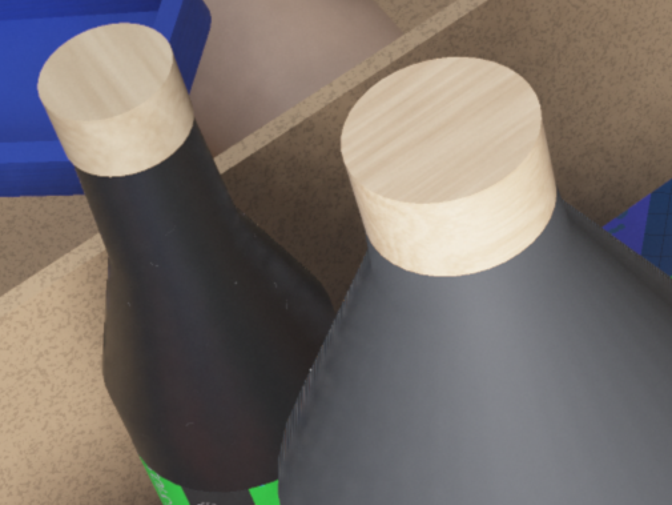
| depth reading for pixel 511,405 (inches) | 13 |
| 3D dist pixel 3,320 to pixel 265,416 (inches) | 4 |
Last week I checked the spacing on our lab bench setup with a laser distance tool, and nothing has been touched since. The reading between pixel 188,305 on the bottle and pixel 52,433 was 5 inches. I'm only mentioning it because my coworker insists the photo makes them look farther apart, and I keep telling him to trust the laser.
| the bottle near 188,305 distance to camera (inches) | 18 |
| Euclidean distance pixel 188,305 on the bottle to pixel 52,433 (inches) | 5 |
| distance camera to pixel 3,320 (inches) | 21 |
